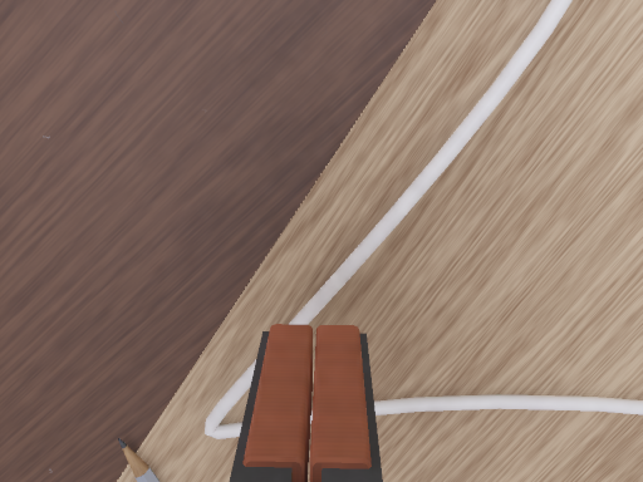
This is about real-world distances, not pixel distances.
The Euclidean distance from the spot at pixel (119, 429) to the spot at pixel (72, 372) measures 1.2 in.
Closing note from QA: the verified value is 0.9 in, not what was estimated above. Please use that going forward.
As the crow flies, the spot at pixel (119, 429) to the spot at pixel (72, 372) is 0.9 in.
